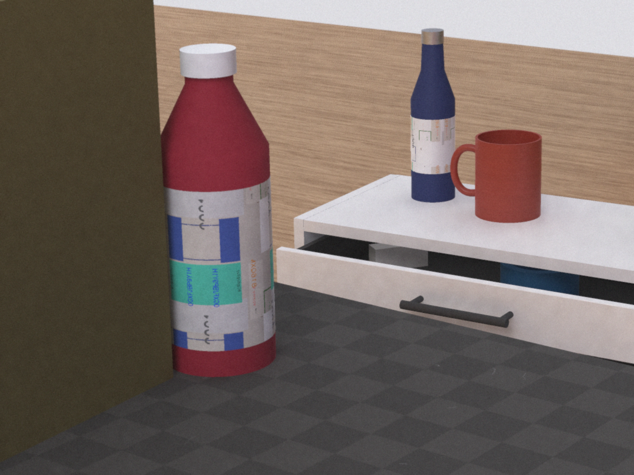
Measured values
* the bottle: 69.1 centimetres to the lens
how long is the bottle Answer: 14.1 centimetres
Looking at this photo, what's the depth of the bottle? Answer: 69.1 centimetres
